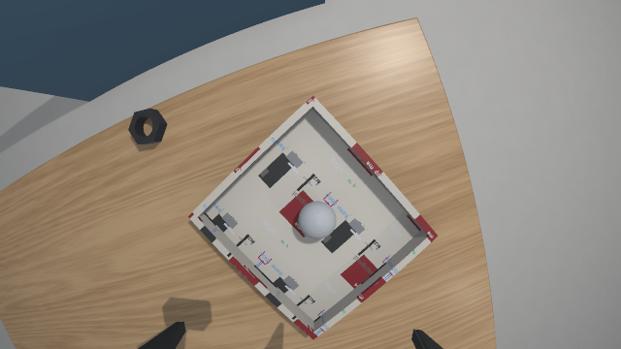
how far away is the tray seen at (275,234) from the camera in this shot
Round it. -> 36 centimeters.
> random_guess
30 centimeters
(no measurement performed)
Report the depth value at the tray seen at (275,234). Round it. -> 36 centimeters.
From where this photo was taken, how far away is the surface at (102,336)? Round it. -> 38 centimeters.
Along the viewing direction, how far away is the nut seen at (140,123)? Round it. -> 34 centimeters.
